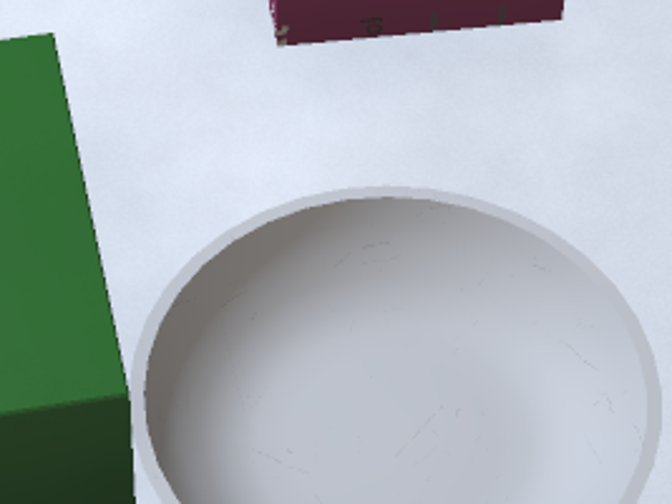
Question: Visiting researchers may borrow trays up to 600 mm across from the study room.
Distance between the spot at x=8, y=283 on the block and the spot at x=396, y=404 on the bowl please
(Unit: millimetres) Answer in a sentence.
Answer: As the crow flies, the spot at x=8, y=283 on the block to the spot at x=396, y=404 on the bowl is 84 mm.

